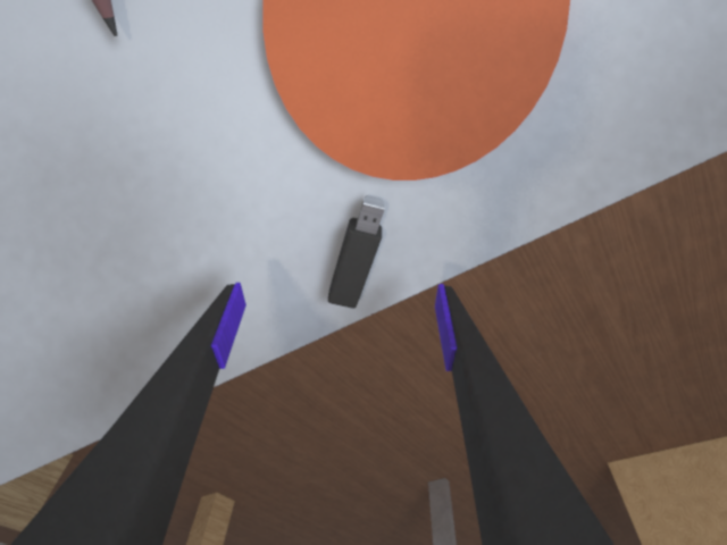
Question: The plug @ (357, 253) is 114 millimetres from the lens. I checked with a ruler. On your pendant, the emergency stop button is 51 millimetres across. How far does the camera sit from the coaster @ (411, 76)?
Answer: 88 millimetres

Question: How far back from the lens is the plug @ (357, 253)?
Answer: 114 millimetres

